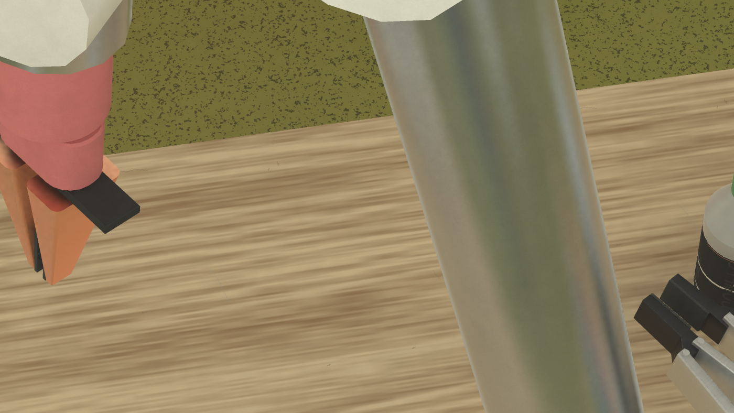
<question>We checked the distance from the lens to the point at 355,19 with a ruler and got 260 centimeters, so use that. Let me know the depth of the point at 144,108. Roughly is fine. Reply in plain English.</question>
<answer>The camera is separated from the point at 144,108 by 252 centimeters.</answer>
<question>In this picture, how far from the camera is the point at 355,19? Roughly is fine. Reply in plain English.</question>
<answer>The distance from the camera to the point at 355,19 is 260 centimeters.</answer>
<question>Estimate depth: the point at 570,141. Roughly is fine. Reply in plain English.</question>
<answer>The z-distance from the camera to the point at 570,141 is 84 centimeters.</answer>
